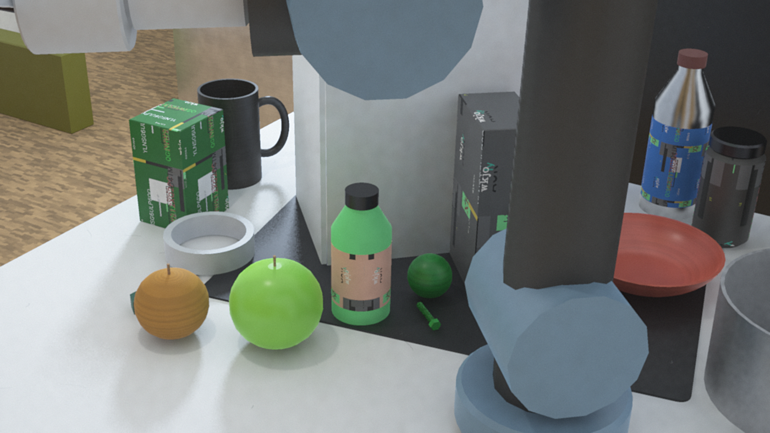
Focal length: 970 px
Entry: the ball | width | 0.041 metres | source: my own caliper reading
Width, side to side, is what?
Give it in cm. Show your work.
Real span = 4.1 cm (as stated)
There's nothing to calculate: the width is 4.1 cm.
